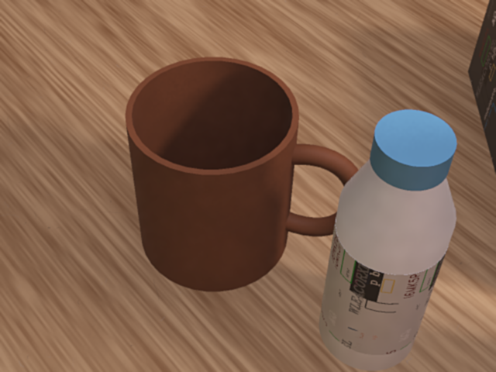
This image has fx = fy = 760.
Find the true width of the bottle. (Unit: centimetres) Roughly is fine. 5 centimetres
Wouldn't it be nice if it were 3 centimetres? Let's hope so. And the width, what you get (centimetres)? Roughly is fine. Around 5 centimetres, I'd say.
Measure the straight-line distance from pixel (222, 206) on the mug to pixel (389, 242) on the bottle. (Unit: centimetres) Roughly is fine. Approximately 8 centimetres.
